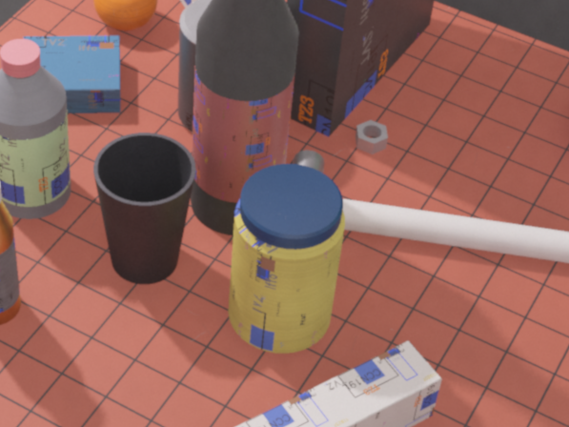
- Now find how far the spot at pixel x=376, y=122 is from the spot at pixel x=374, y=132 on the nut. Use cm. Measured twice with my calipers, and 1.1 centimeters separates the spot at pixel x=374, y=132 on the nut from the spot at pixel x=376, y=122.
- It comes to 1.1 centimeters.
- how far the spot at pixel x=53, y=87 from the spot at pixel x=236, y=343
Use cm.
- 29.9 centimeters
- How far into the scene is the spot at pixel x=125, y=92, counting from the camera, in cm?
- It's 152.3 centimeters away.
